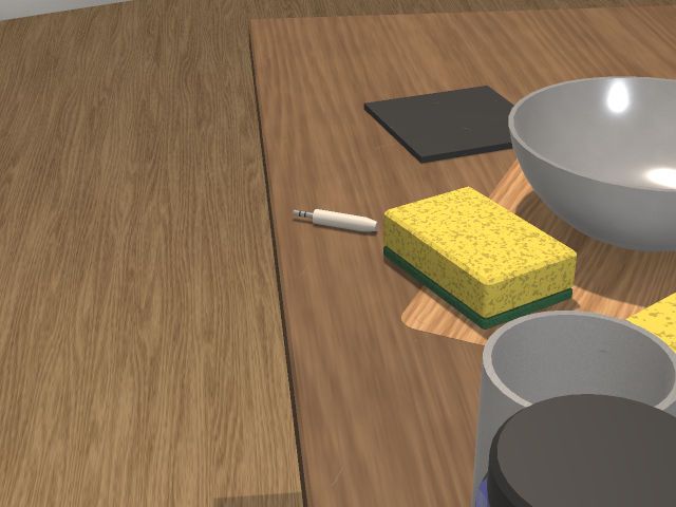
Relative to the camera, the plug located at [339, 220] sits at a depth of 0.682m.
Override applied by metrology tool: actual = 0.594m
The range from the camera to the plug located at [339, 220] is 0.594m.
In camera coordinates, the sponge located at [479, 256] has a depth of 0.521m.
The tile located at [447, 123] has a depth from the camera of 0.709m.
